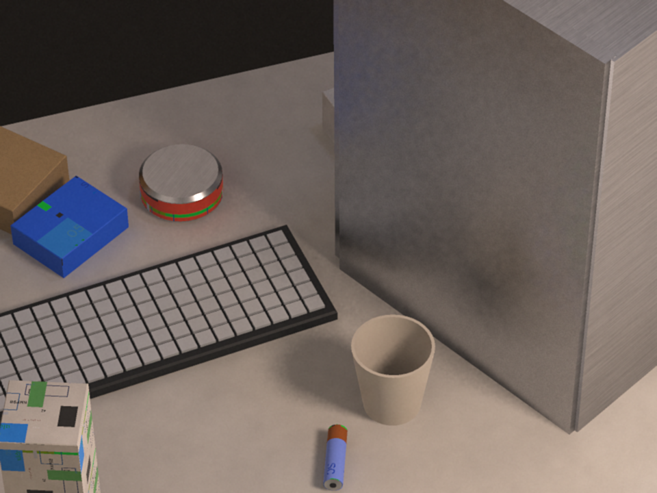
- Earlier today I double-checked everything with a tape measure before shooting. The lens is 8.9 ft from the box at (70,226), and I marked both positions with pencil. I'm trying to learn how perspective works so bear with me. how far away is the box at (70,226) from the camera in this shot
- 8.9 ft
